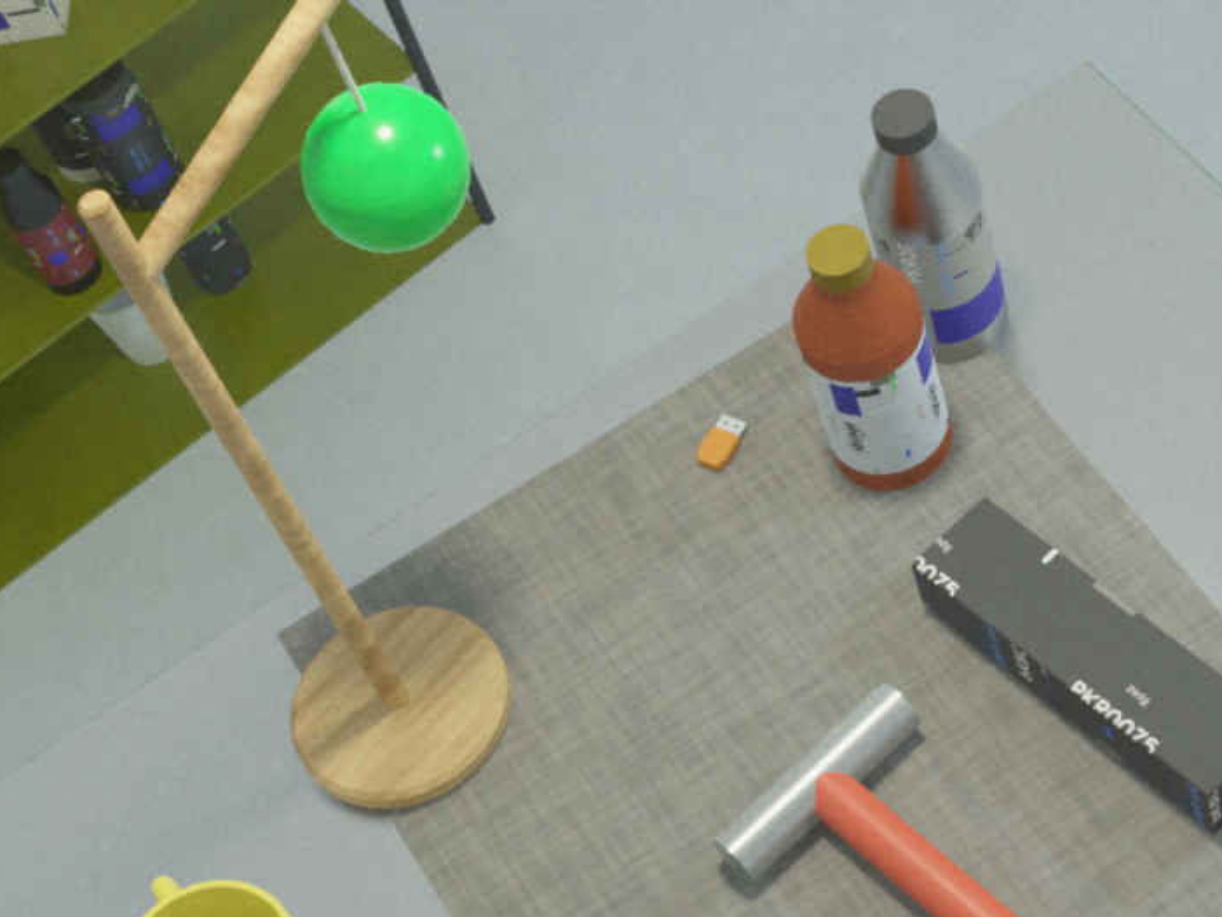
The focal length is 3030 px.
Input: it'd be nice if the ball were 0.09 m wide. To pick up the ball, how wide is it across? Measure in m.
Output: It measures about 0.07 m.
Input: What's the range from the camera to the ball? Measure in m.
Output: I'd say 1.24 m.
